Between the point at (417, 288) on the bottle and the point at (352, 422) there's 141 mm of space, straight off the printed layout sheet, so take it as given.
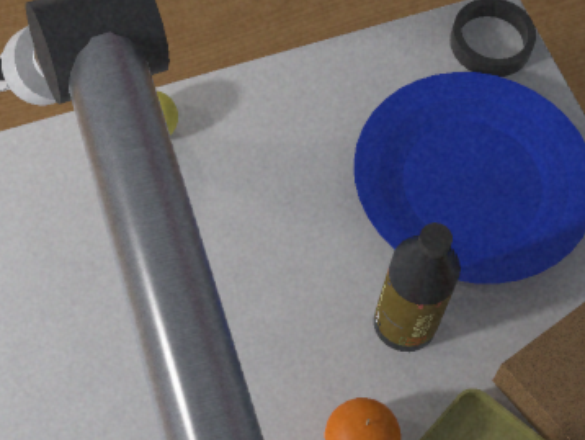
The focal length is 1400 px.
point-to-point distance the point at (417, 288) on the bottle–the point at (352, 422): 141 mm
